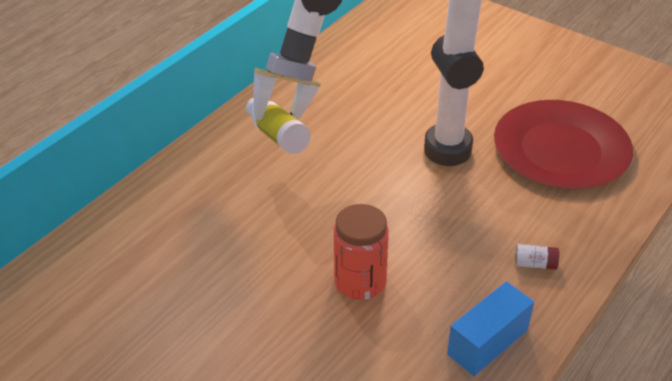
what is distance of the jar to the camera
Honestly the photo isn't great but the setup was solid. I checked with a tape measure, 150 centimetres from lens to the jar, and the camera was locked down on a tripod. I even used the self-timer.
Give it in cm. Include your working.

Distance from the camera ≈ 150.0 cm (as stated)
There's nothing to calculate: the depth is 150.0 cm.
